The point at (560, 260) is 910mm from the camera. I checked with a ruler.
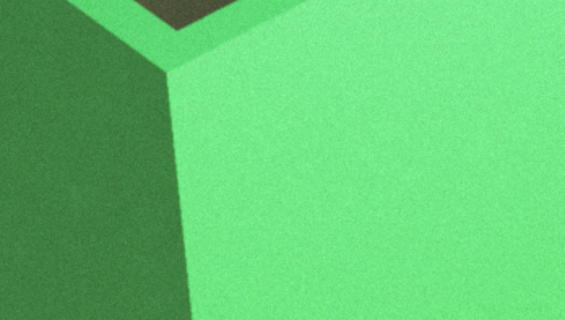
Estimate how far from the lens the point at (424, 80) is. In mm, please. 852mm.
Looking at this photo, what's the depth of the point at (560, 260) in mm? The answer is 910mm.
